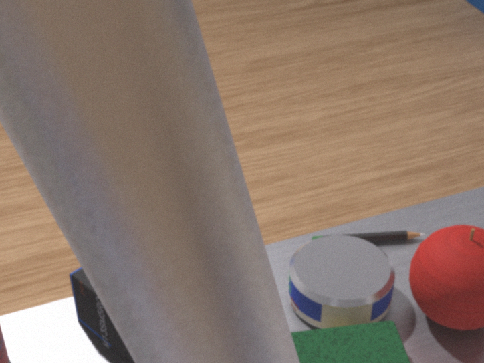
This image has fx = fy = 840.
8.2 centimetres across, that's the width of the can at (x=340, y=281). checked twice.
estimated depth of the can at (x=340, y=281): 64.6 centimetres
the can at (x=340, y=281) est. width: 8.2 centimetres
